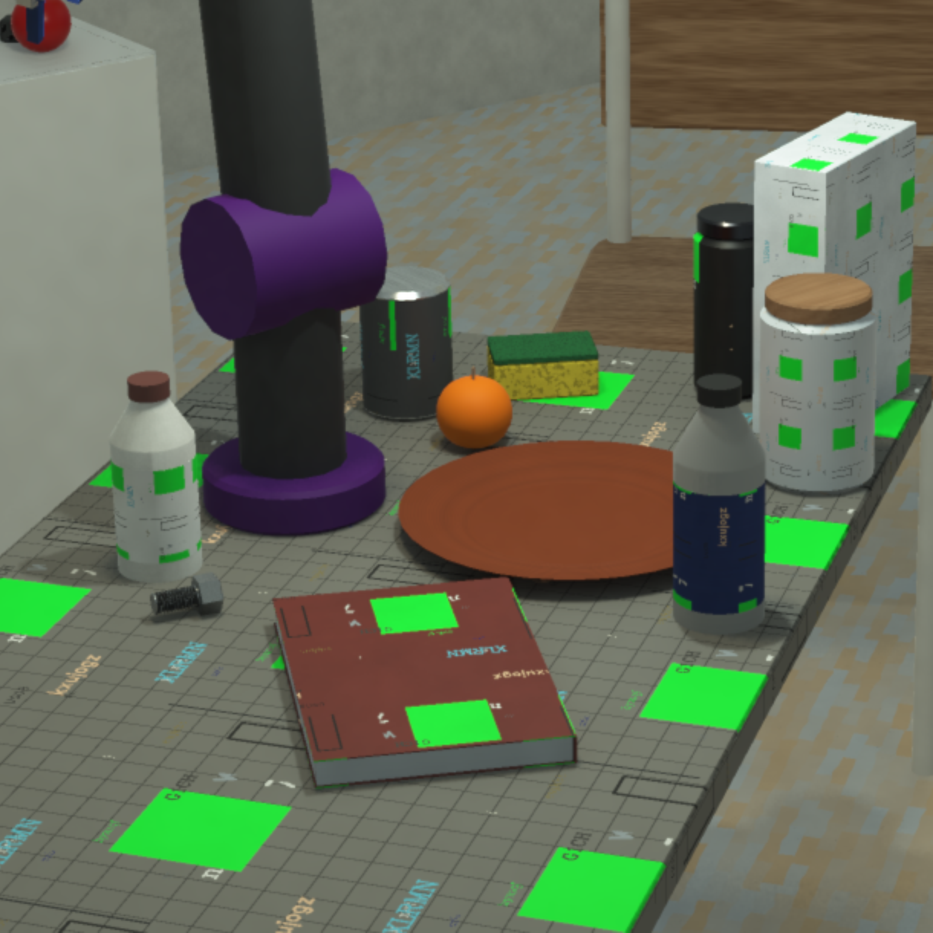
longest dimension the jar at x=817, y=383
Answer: 0.17 m
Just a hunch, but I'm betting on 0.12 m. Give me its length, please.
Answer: 0.17 m
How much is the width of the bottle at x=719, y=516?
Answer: 0.06 m
